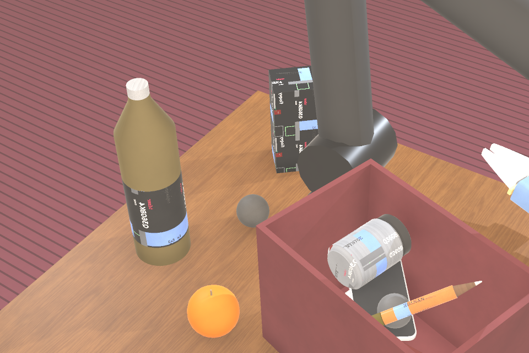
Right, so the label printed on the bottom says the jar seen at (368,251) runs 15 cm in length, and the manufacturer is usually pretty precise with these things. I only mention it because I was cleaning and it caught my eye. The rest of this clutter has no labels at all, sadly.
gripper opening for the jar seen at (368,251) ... 9 cm.
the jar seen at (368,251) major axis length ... 15 cm.
